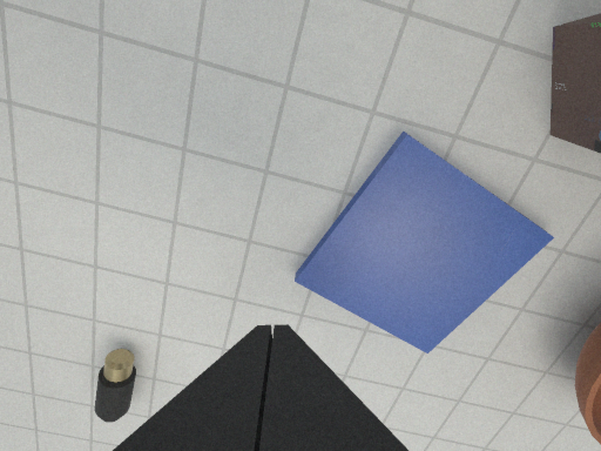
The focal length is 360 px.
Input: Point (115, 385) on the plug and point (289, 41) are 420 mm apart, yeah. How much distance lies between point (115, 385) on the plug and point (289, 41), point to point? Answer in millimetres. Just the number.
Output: 420
